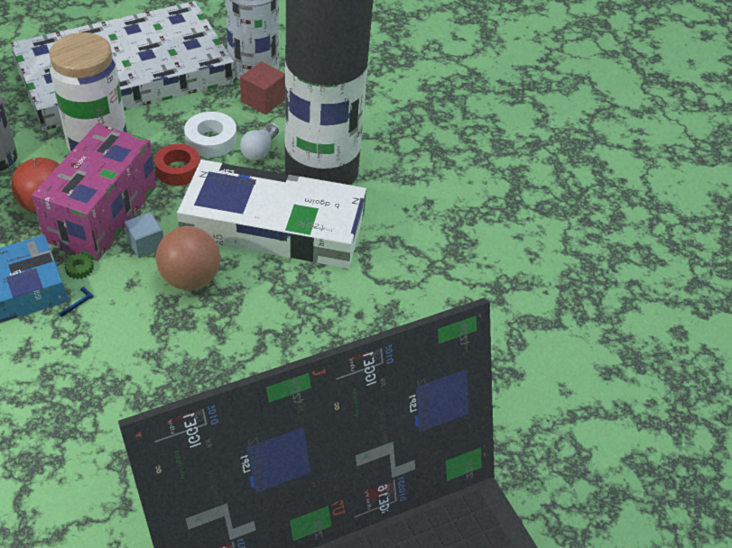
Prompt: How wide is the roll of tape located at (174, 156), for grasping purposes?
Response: 49mm

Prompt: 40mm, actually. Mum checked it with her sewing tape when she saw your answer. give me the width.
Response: 40mm

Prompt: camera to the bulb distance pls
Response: 892mm

